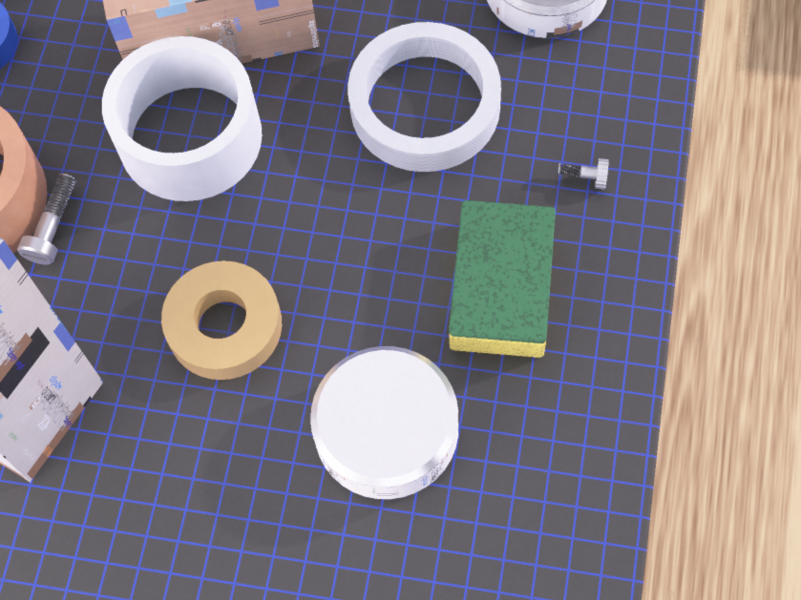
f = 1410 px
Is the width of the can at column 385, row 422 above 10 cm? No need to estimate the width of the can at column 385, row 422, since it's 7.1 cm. no
